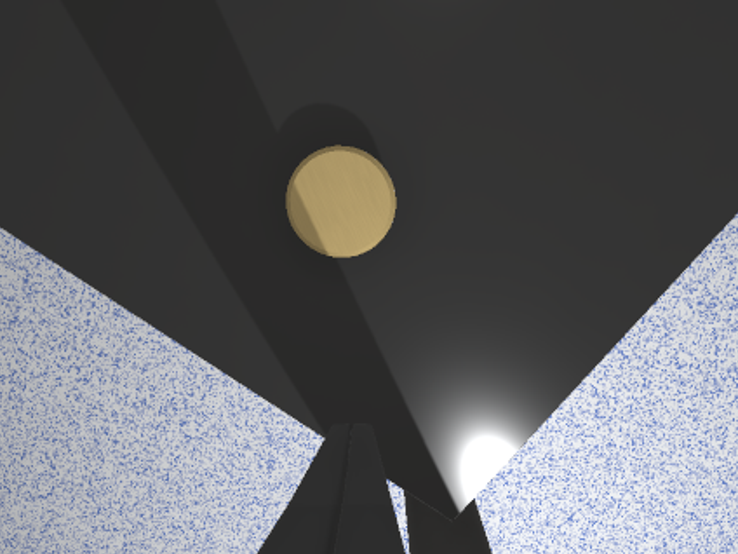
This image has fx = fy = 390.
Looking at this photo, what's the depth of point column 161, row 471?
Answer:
126.9 centimeters or so.
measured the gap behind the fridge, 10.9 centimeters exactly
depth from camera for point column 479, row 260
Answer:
It's roughly 34.1 centimeters from the lens.
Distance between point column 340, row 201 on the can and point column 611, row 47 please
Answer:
It comes to 24.5 centimeters.
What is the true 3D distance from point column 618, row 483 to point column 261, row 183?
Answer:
I get 148.1 centimeters.
